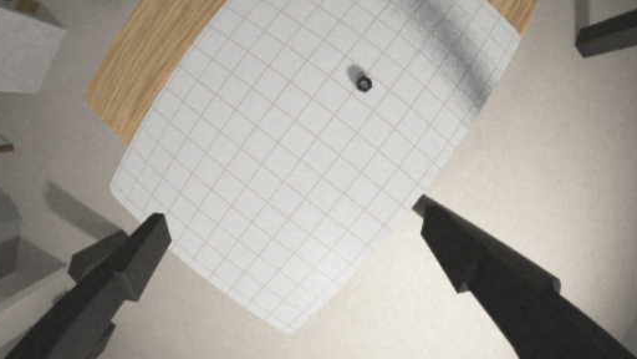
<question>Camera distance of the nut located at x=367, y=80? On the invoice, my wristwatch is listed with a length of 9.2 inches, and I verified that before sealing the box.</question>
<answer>I'd say 13.6 inches.</answer>
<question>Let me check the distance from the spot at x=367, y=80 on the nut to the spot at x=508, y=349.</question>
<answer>roughly 90.3 inches</answer>
